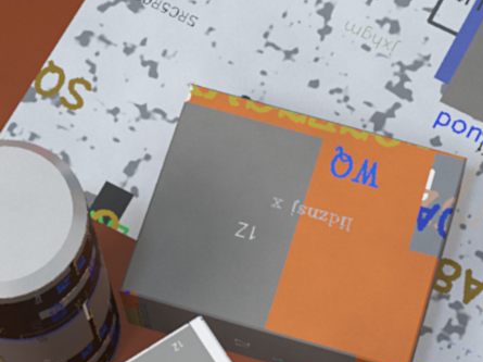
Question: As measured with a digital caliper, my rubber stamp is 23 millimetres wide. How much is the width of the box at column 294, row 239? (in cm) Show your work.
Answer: Depth ≈ 69.9 cm
Edges: (151, 199), (434, 279)
Apparent size = √((434 - 151)² + (279 - 199)²) = 294 px
Focal length ≈ 1930 px
Real size = depth · apparent size / focal length = 69.9 · 294 / 1930 = 10.6 cm
